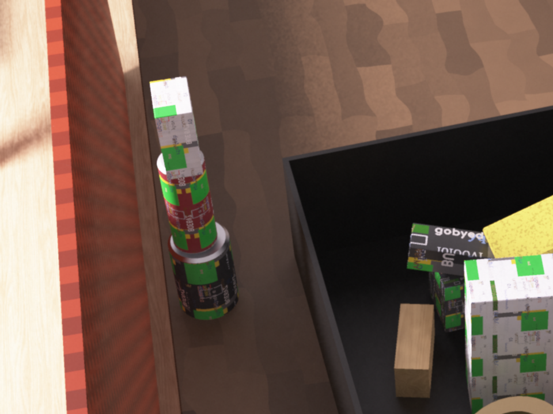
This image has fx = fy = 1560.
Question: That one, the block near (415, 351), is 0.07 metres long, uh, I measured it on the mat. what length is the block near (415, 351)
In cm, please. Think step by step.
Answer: Physical span = 7.0 cm (your figure)
No estimate is needed, so the answer is 7.0 cm.
